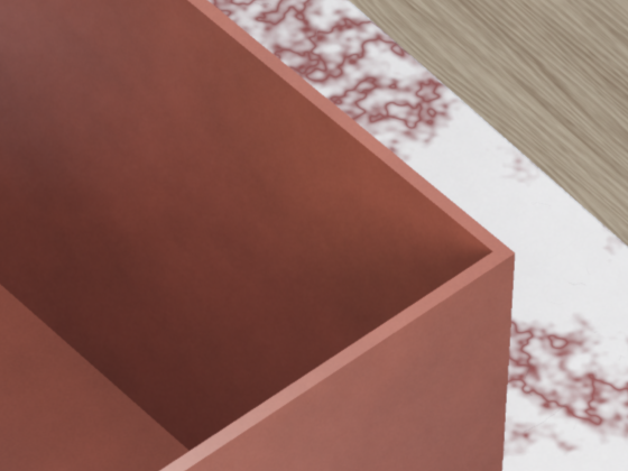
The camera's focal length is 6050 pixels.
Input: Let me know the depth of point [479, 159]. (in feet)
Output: 7.1 feet
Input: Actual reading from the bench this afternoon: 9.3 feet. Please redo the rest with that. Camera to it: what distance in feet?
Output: 9.3 feet
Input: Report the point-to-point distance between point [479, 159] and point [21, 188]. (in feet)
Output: 0.8 feet
